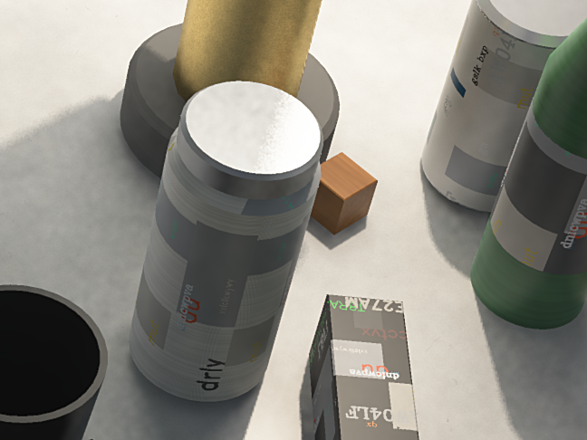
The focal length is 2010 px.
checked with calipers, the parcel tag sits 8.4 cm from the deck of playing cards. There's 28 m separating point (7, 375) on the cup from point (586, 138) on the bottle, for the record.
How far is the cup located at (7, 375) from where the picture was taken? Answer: About 83.4 cm
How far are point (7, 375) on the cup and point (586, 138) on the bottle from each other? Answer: That 28 m doesn't fit this picture. I'd estimate 28.2 cm.
